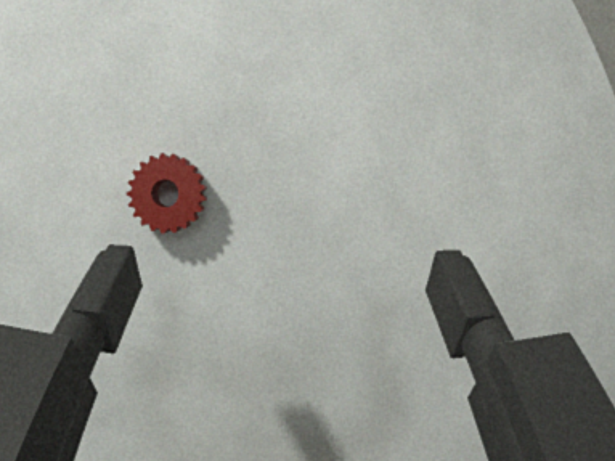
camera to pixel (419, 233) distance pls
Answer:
219 mm
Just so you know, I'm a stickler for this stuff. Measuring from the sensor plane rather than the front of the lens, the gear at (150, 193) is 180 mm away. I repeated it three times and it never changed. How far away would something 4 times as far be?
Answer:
720 mm
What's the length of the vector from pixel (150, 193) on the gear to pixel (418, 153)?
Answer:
139 mm
